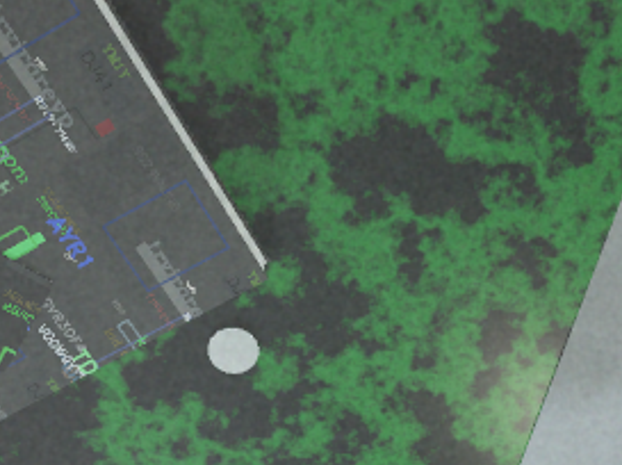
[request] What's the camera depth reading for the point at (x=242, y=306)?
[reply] approx. 0.423 m
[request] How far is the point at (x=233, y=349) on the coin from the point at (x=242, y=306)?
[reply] approx. 0.023 m
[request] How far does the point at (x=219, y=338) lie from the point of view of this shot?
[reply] approx. 0.426 m
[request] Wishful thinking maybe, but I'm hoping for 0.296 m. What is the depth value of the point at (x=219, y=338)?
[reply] approx. 0.426 m
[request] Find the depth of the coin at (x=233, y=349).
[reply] approx. 0.428 m
